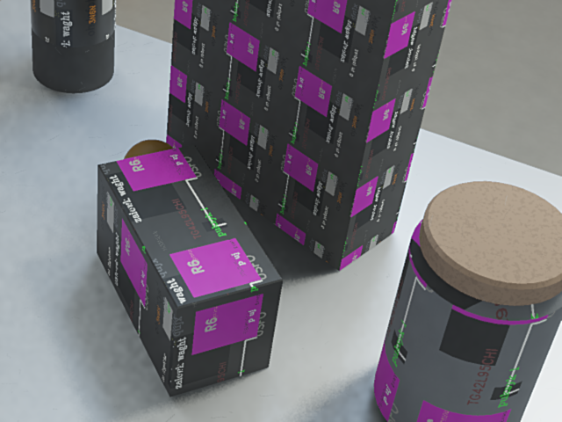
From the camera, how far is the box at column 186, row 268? Roughly 60.8 centimetres
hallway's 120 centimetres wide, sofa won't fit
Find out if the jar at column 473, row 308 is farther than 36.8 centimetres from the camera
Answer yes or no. Yes
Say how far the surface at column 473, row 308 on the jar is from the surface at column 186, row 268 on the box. Roughly 15.5 centimetres
